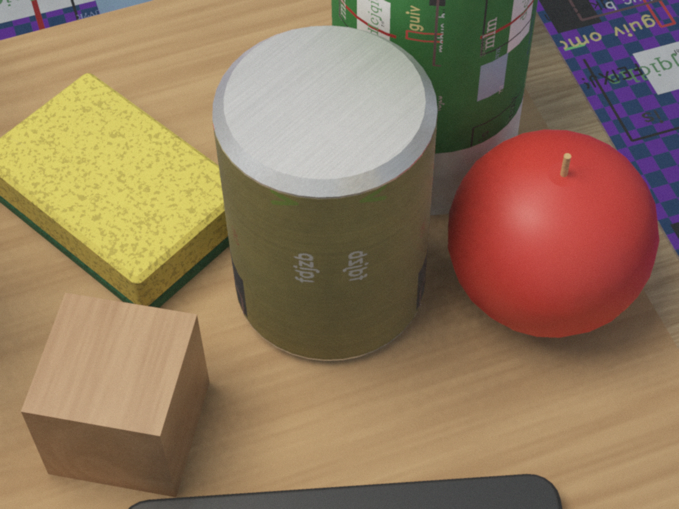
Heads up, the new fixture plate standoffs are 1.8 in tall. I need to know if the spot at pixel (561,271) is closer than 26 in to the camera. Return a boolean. True
